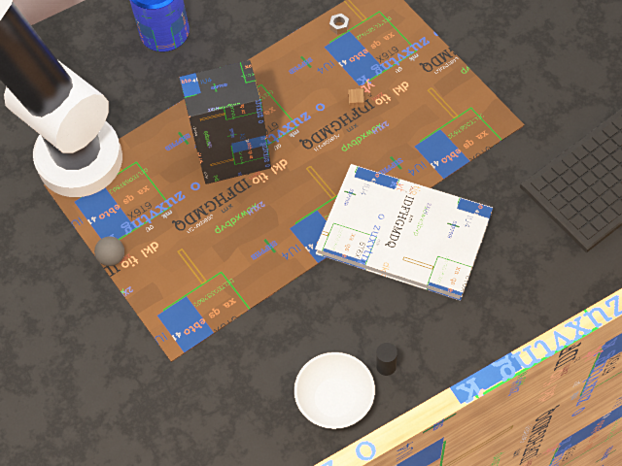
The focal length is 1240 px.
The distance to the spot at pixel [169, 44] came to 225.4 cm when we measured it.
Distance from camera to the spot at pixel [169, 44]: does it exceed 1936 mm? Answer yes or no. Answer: Yes.
